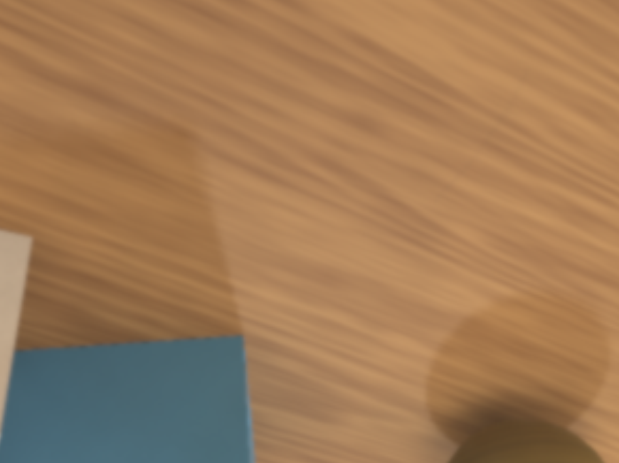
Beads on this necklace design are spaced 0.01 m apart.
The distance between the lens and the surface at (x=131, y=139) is 0.16 m.
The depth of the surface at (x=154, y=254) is 0.18 m.
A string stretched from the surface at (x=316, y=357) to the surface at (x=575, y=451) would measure 0.06 m.
